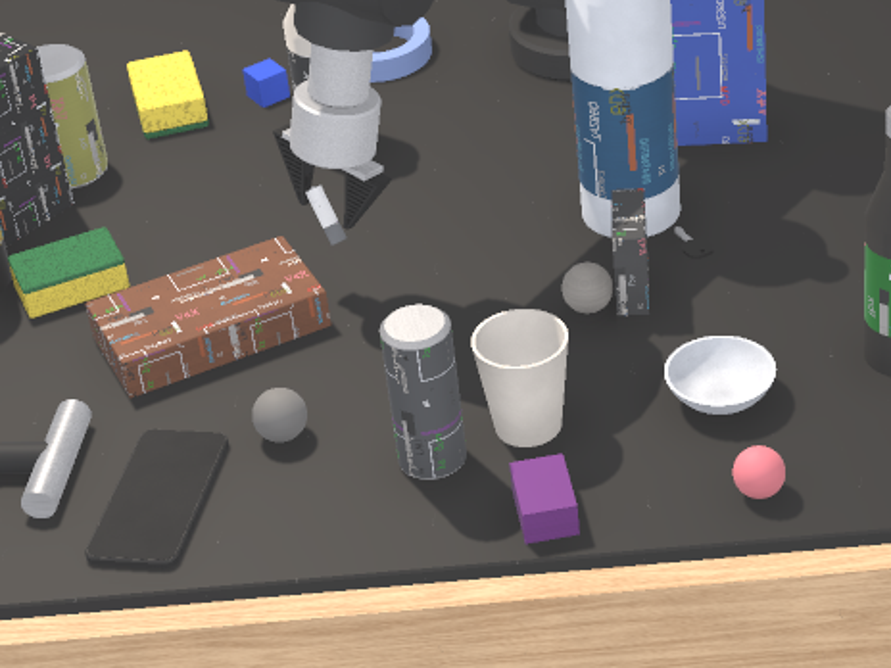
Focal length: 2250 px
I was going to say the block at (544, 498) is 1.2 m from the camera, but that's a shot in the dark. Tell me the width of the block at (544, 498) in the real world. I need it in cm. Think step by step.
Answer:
Depth ≈ 165.3 cm
Edge pixels: (515, 504), (573, 493)
Size in the image = √((573 − 515)² + (504 − 493)²) = 59 px
Physical size = depth × size in the image / focal length = 165.3 × 59 / 2250 = 4.3 cm
